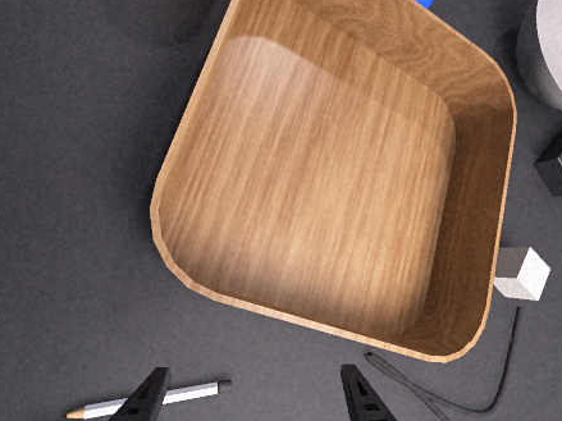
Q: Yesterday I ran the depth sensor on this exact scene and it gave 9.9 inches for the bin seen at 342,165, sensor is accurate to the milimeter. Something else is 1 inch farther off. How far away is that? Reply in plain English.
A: That comes to 10.9 inches.
